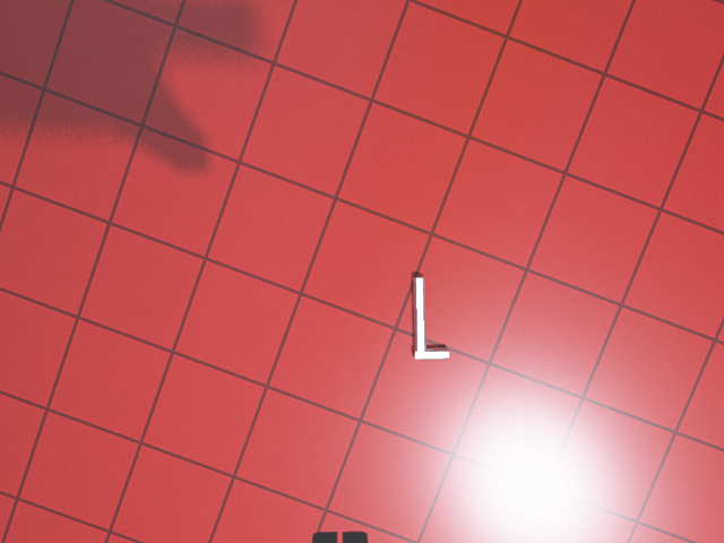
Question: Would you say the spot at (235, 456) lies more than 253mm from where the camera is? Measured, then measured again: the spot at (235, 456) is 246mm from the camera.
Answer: No.

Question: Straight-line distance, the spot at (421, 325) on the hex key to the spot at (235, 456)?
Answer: ~90mm.

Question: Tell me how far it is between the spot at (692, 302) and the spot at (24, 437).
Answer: ~266mm.

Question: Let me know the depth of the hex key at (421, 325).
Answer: ~237mm.

